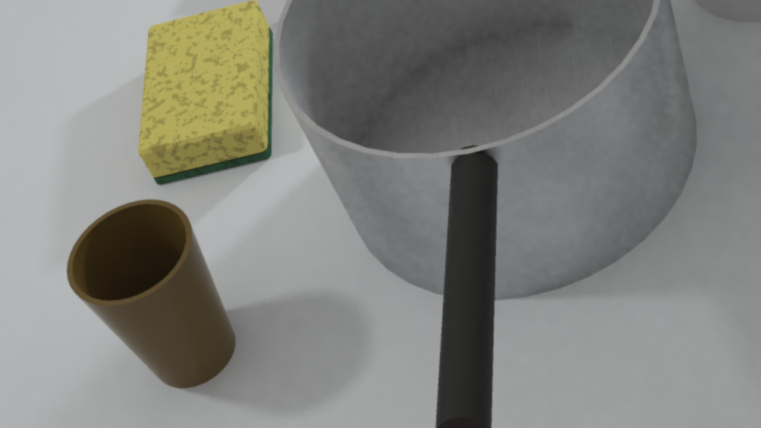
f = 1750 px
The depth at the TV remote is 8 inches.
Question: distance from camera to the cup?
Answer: The cup sits about 33.4 inches away.

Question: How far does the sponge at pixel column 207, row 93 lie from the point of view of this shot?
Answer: 39.5 inches, roughly.

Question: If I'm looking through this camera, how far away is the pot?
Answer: 39.3 inches.

